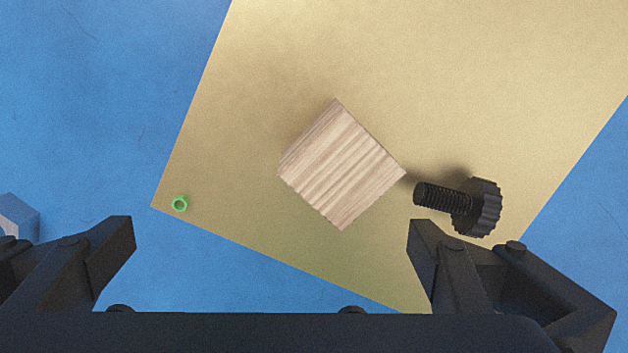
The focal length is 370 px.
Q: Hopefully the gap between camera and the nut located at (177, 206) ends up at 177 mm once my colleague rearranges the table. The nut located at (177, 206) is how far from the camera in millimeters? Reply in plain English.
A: Depth: 248 mm.
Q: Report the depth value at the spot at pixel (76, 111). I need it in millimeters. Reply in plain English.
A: I'd say 229 mm.
